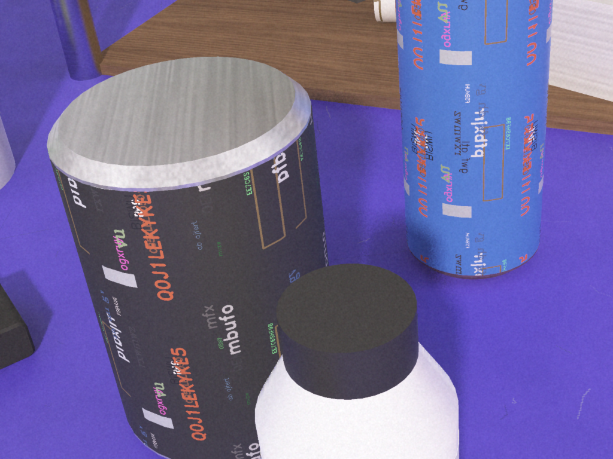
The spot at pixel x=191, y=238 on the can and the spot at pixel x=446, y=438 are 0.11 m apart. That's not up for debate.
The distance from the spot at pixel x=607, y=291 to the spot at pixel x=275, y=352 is 0.193 m.
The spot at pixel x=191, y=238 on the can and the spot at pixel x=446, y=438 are 0.11 m apart.
